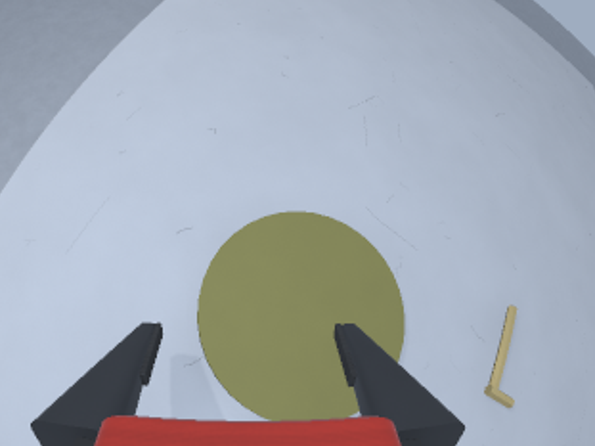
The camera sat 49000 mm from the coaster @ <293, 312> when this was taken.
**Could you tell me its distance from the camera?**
Roughly 155 mm. The 49000 mm figure must have the wrong number or unit.

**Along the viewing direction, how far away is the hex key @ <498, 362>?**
Approximately 179 mm

